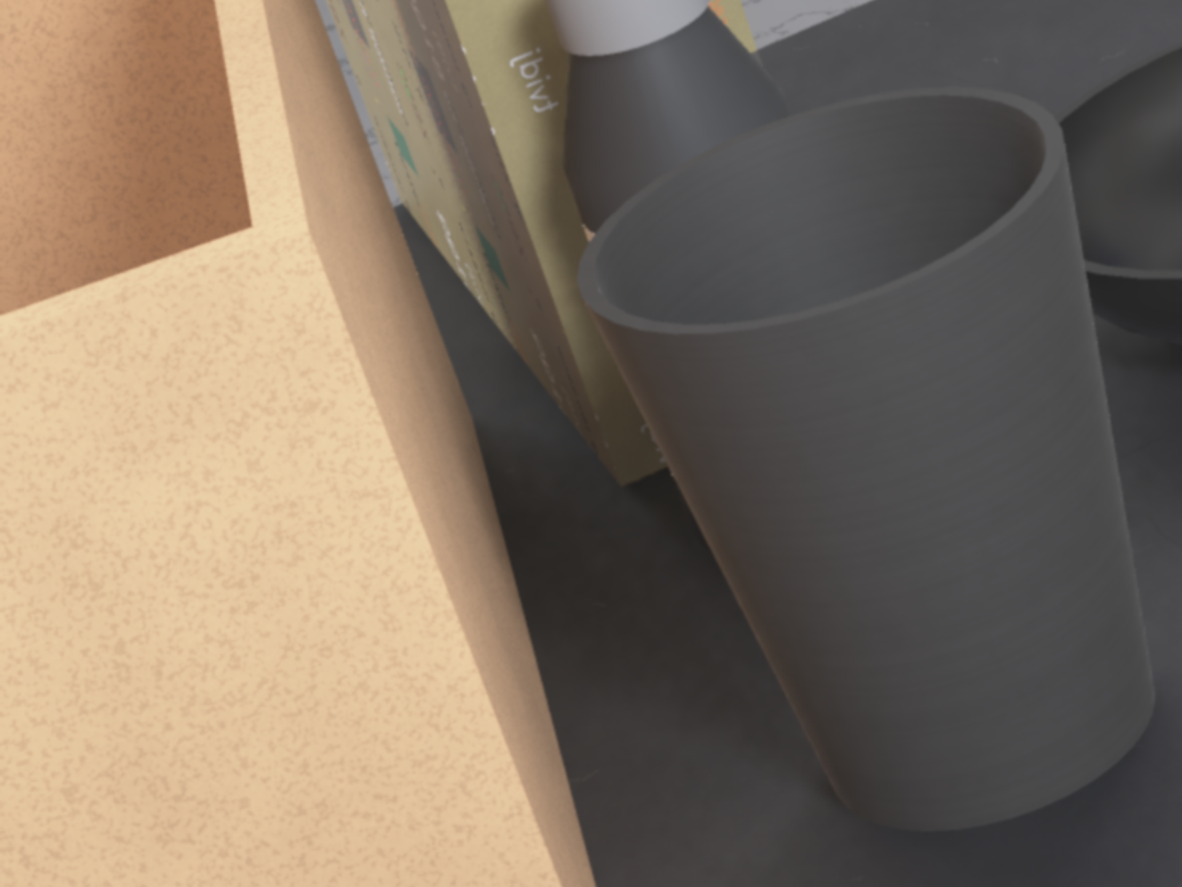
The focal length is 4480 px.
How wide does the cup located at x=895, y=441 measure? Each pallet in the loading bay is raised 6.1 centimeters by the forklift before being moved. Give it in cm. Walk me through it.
Distance ≈ 75.4 cm
Opposite edges: (686, 499), (1111, 429)
Size in the image = sqrt((1111 - 686)^2 + (499 - 429)^2) = 431 px
True size = distance * size in the image / focal length = 75.4 * 431 / 4480 = 7.3 cm
